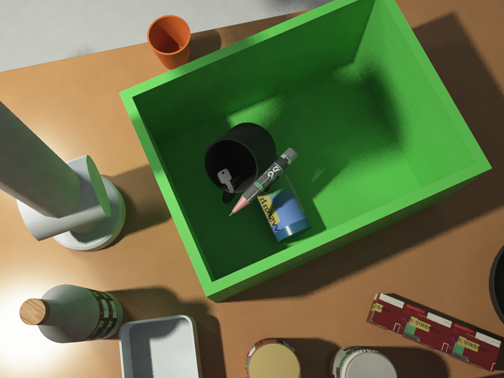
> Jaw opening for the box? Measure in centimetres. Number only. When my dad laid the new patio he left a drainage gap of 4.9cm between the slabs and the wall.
4.9
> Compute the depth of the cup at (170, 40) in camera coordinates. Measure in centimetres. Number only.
102.6
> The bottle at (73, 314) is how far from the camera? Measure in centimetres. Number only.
72.4
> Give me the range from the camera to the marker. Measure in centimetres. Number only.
82.6
